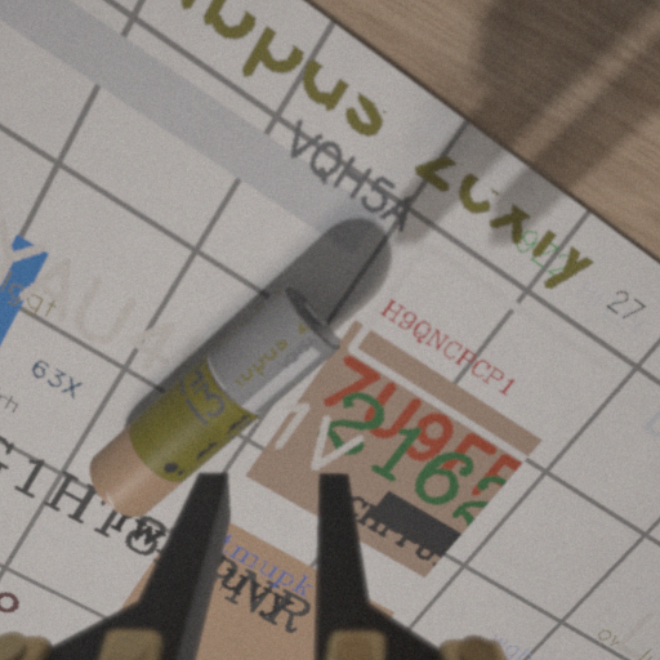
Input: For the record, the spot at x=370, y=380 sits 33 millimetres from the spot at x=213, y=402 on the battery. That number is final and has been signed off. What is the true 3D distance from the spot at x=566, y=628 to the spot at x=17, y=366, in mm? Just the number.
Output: 136
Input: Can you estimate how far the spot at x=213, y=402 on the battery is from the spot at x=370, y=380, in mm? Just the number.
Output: 33
